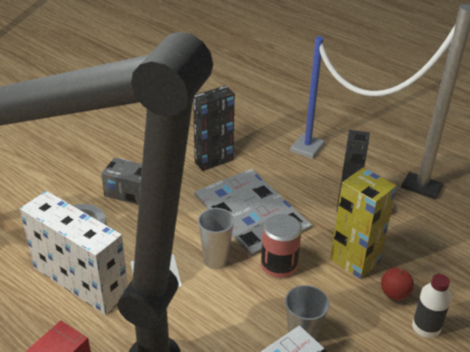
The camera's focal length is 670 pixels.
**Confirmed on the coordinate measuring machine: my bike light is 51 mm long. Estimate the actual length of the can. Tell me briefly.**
I make the can about 126 mm.

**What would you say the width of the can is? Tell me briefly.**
70 mm

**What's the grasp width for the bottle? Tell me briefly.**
50 mm wide.

